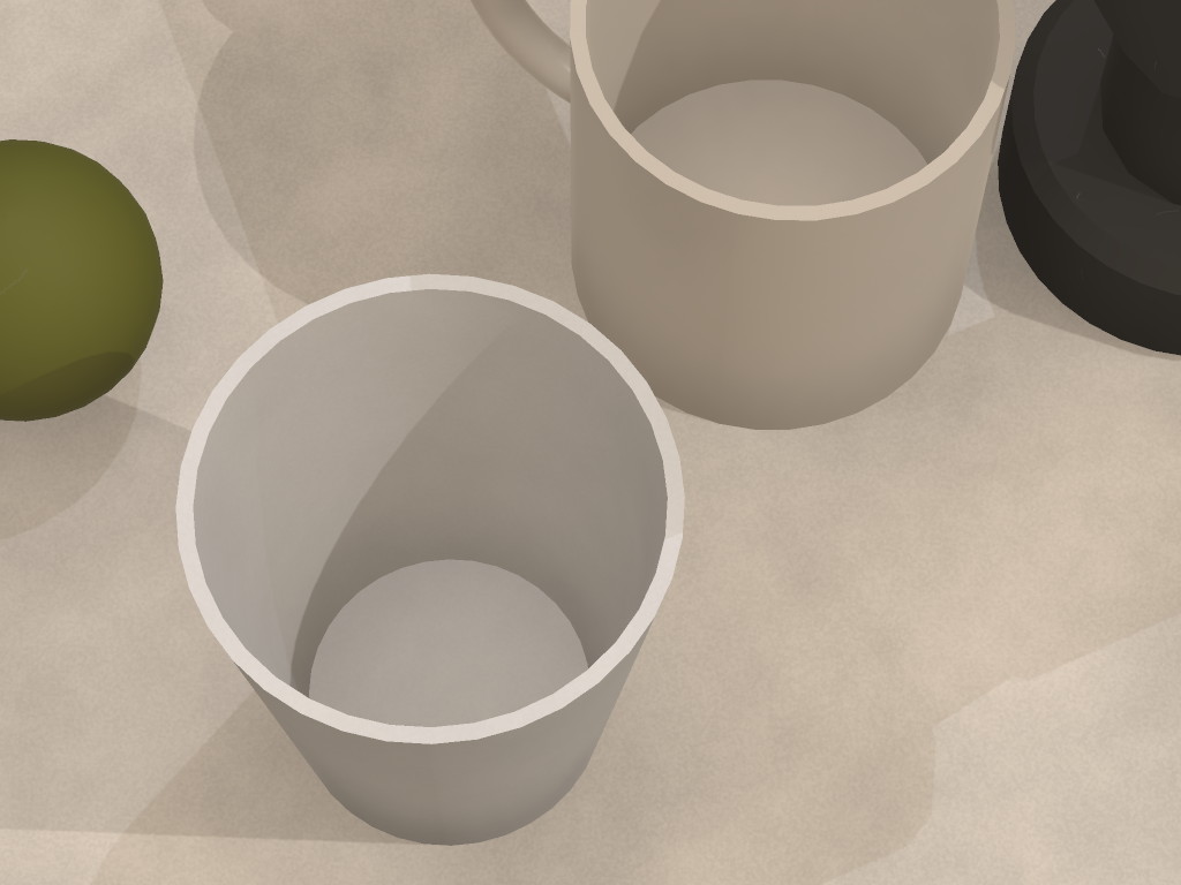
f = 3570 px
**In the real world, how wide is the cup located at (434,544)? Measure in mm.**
88 mm.

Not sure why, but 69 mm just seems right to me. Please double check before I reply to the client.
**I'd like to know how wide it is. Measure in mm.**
88 mm.

